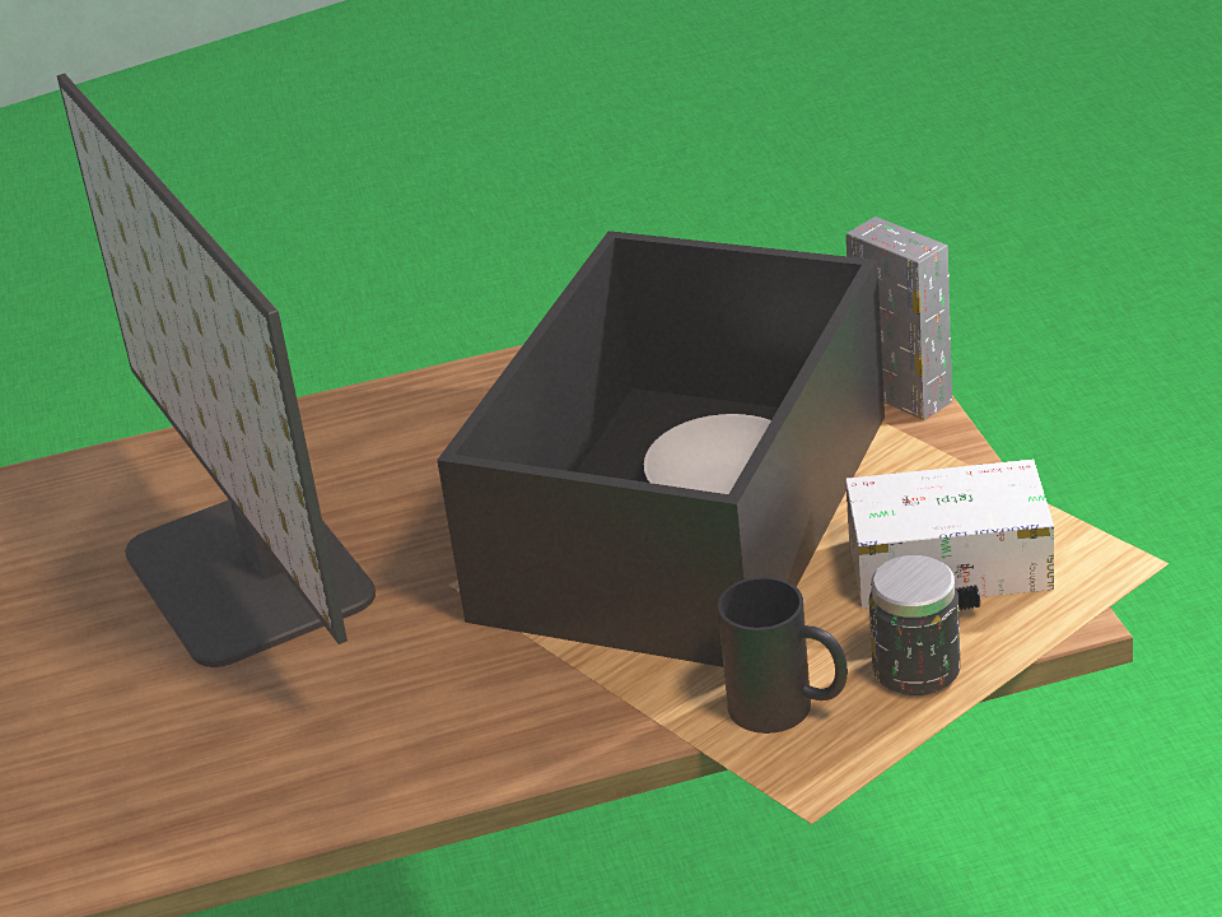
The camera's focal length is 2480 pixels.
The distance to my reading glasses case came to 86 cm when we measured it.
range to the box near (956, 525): 205 cm
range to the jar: 194 cm
